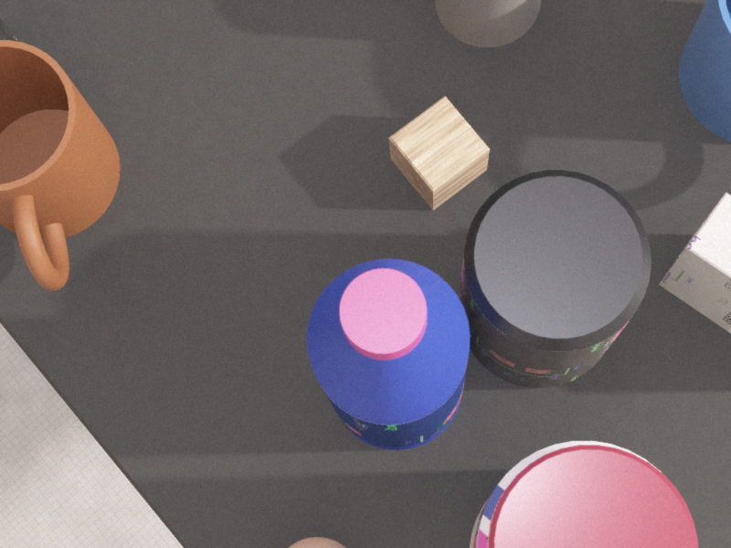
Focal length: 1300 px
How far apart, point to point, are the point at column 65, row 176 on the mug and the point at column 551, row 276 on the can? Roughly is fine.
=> ~22 centimetres
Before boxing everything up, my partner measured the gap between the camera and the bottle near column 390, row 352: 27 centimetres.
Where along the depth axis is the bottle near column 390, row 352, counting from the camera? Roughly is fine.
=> 27 centimetres
